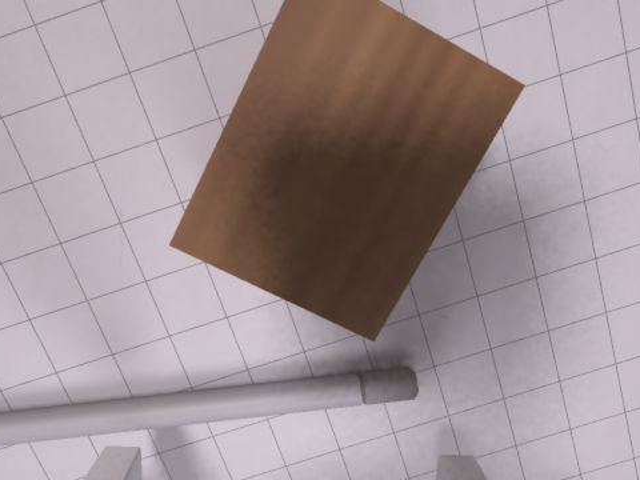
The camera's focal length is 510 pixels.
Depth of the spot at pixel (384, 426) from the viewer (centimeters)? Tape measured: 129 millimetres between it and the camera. 12.9
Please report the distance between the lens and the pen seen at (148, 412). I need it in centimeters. 11.6
